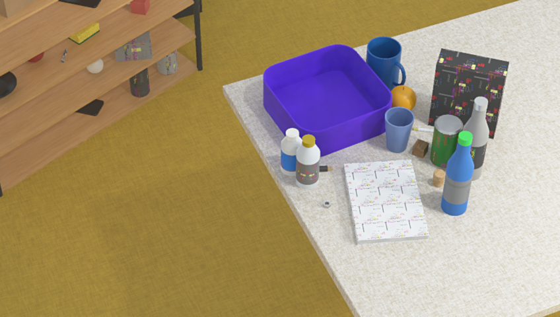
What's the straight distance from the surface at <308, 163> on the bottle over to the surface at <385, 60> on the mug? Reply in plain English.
roughly 1.3 ft
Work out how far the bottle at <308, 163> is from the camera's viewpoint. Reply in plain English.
Close to 9 ft.
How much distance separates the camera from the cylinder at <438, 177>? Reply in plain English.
Estimated at 9.1 ft.
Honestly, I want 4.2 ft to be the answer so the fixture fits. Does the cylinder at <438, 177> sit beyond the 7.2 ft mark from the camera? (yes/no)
yes
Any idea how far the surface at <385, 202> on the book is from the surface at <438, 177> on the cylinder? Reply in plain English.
Close to 0.5 ft.
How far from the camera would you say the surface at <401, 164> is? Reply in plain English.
9.3 ft, roughly.
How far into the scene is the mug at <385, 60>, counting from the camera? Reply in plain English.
It's about 9.7 ft away.
